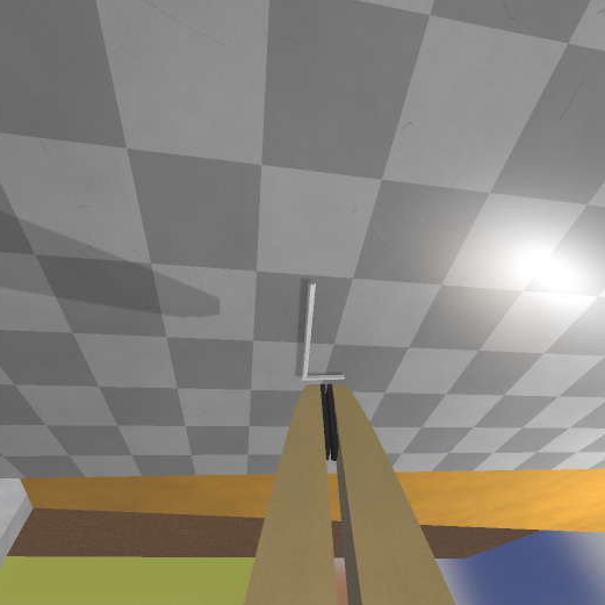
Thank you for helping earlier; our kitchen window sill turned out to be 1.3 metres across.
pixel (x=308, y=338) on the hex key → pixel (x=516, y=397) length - 0.158 metres.
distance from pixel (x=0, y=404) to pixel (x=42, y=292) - 0.099 metres.
